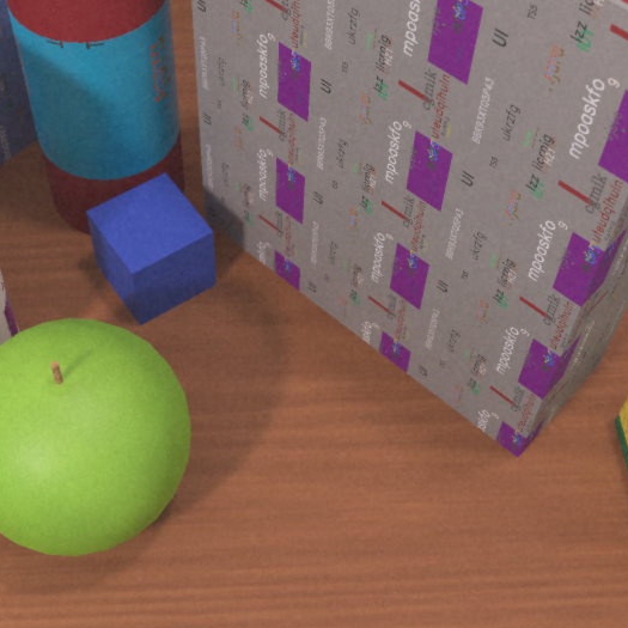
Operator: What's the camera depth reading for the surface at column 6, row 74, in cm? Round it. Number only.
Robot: 47
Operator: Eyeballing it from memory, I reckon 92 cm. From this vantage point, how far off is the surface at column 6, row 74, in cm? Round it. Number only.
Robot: 47
